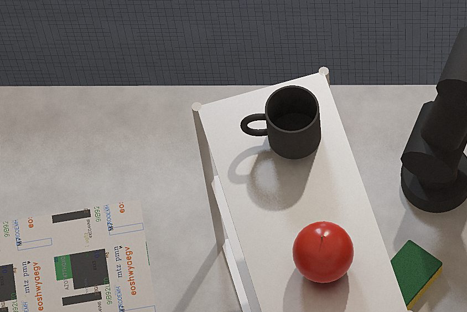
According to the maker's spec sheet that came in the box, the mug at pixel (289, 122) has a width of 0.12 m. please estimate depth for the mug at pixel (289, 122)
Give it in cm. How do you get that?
Physical span ≈ 12.0 cm, as given
Endpoints: (269, 143), (317, 101)
Span in the image = sqrt((317 - 269)^2 + (143 - 101)^2) = 64 px
Focal length ≈ 2170 px
Depth = focal length * physical span / span in the image = 2170 * 12.0 / 64 = 406.9 cm
